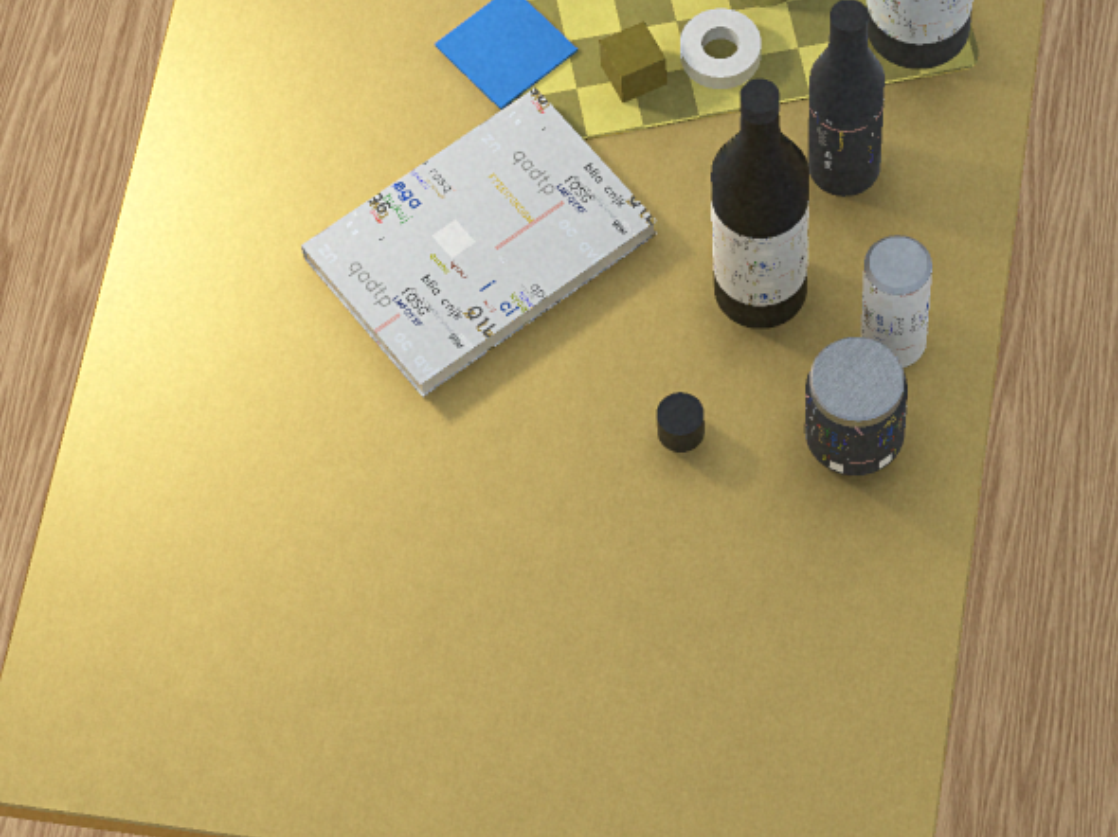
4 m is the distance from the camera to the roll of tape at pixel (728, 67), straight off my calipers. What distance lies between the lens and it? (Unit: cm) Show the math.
Depth = 400.0 cm (from the question)
Answer: 400.0 cm
